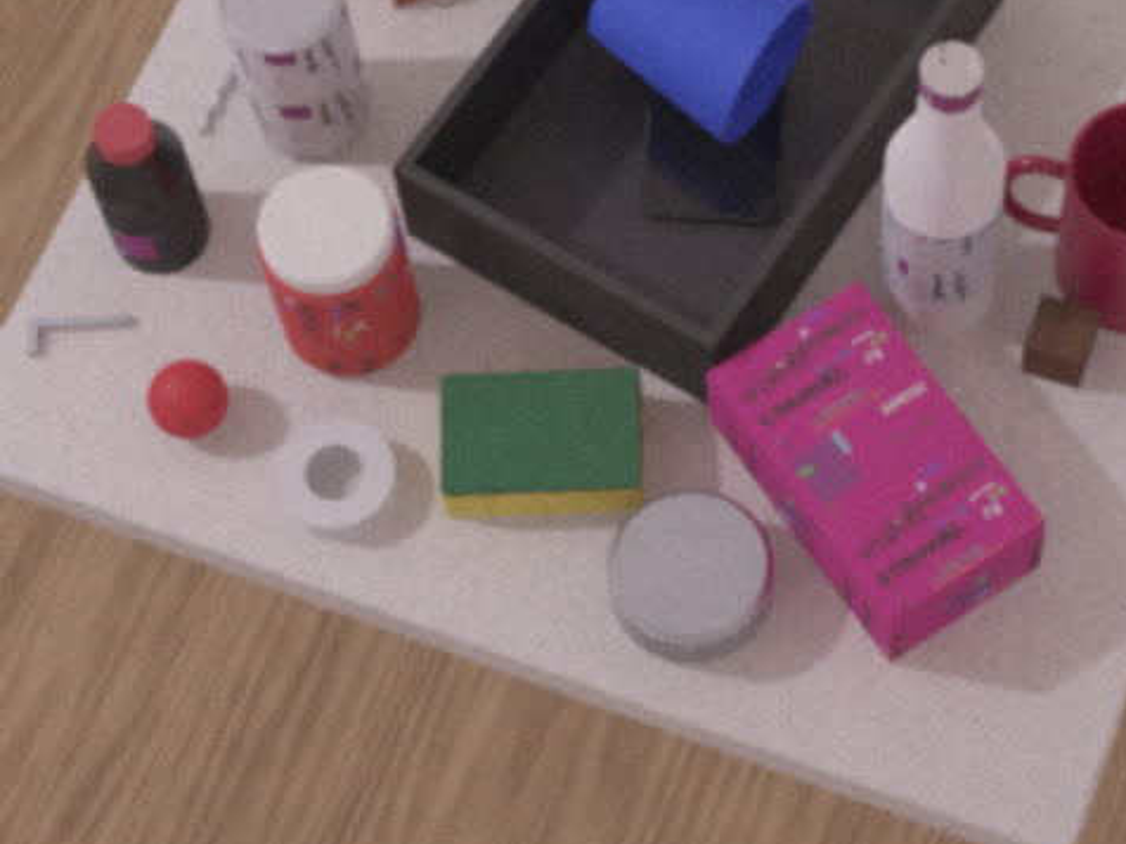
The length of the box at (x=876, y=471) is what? ~17 cm
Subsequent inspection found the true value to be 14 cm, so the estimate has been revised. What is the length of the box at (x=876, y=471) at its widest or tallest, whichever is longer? 14 cm
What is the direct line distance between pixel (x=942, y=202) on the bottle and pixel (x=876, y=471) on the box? ~11 cm
